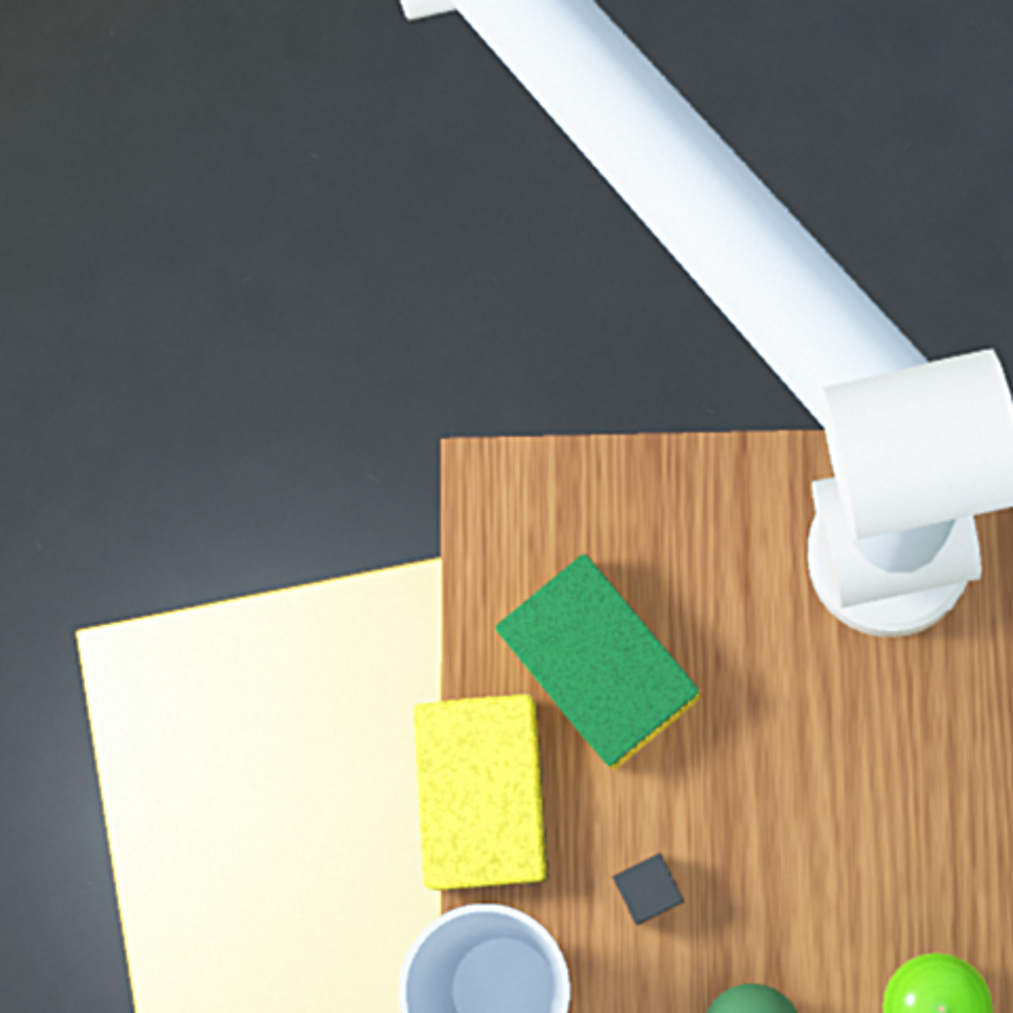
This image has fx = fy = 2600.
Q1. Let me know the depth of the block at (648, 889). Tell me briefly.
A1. Relative to the camera, the block at (648, 889) sits at a depth of 1.46 meters.

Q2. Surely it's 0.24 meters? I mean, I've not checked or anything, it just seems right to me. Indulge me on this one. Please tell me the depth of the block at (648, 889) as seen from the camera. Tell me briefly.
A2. The block at (648, 889) is at a depth of 1.46 meters.

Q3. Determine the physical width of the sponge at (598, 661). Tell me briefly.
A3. The width across the sponge at (598, 661) works out to 0.07 meters.

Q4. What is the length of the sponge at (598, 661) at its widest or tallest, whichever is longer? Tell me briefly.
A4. Along its longest axis, the sponge at (598, 661) measures 0.11 meters.

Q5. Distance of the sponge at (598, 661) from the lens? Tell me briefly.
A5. Along the camera's viewing axis, the sponge at (598, 661) is 1.48 meters out.

